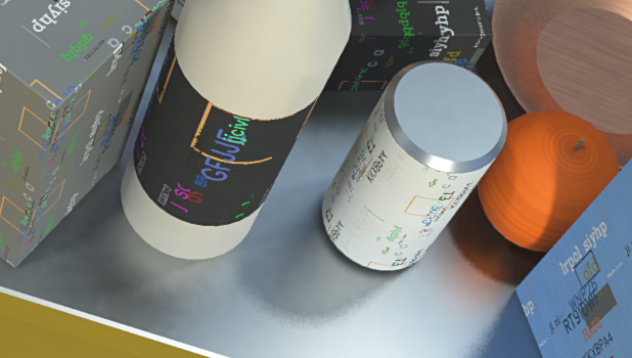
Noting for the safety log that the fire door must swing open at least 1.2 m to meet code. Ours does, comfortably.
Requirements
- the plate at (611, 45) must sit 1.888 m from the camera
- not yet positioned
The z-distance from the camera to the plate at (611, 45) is 1.027 m.
